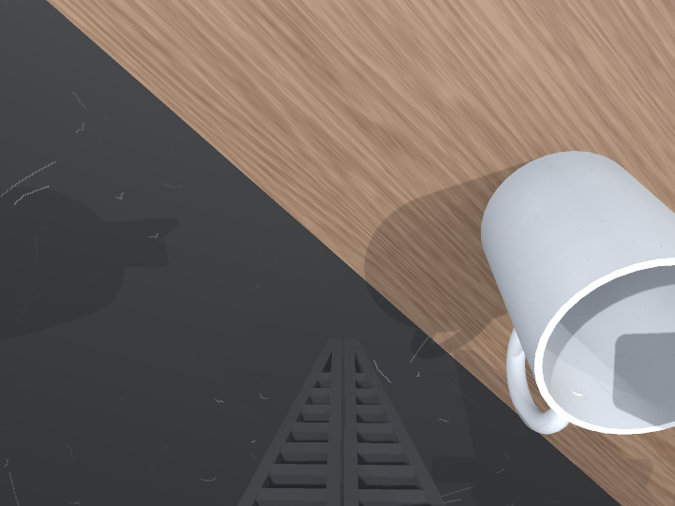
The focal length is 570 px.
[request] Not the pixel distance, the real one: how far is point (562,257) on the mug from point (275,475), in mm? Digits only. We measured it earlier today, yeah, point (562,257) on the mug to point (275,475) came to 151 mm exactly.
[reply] 151
